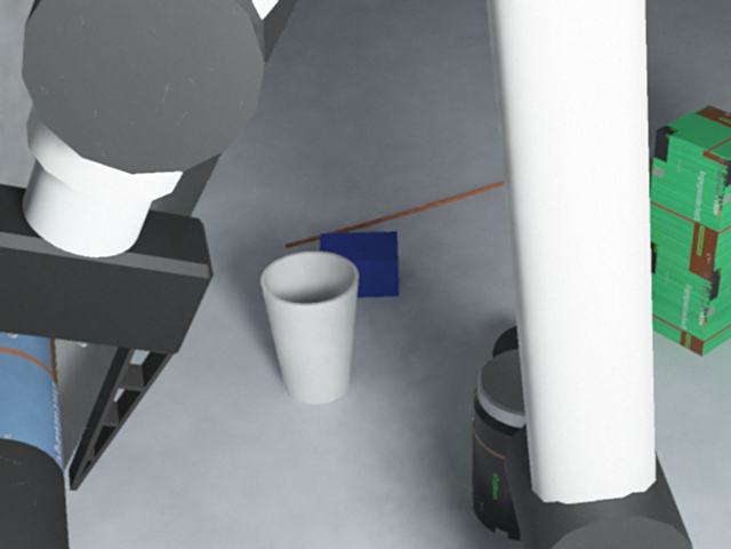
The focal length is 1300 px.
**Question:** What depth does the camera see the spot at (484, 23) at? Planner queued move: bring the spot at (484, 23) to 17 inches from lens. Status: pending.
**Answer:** The camera sees the spot at (484, 23) at a depth of 72.4 inches.

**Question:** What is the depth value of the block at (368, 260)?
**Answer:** The block at (368, 260) is at a depth of 49.5 inches.

